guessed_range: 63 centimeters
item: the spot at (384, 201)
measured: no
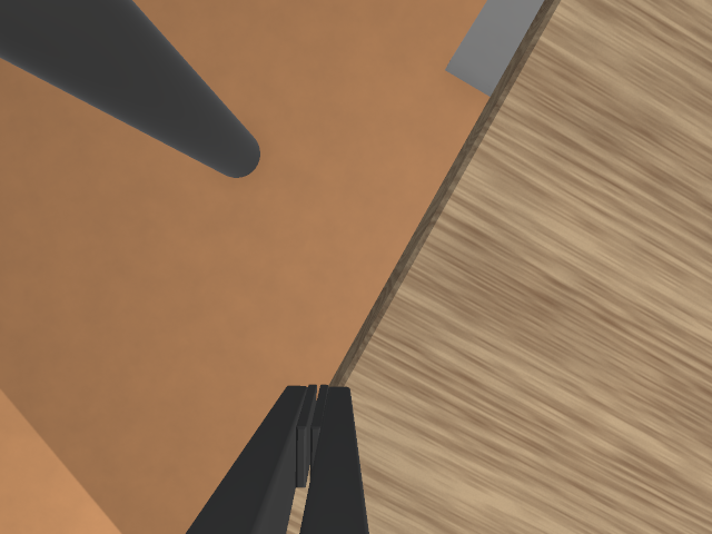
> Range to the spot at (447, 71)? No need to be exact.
around 85 centimeters
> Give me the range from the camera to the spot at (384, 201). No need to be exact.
around 86 centimeters
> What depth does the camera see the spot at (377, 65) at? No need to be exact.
around 84 centimeters
